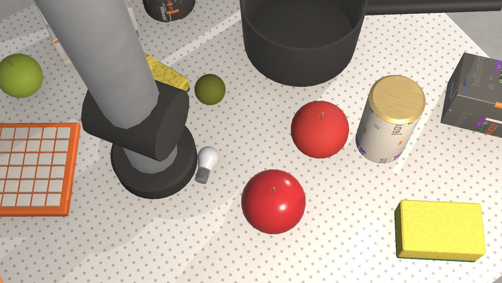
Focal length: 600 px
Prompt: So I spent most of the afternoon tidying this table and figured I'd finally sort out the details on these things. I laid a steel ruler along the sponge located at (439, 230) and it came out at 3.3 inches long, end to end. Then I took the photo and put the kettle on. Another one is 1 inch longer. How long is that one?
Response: 4.3 inches

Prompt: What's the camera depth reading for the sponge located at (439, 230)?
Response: About 22.8 inches

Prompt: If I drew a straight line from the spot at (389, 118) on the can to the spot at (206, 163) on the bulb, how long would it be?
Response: About 7.7 inches

